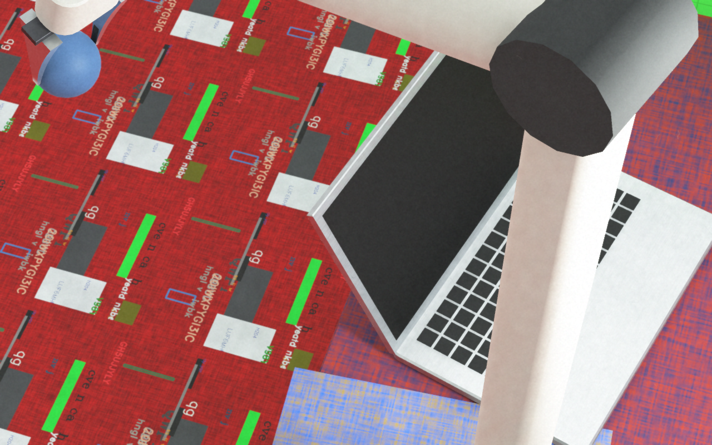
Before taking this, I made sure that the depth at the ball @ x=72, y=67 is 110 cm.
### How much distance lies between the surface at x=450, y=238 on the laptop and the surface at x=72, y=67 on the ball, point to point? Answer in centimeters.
40.7 centimetres

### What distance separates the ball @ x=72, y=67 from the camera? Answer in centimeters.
110 centimetres

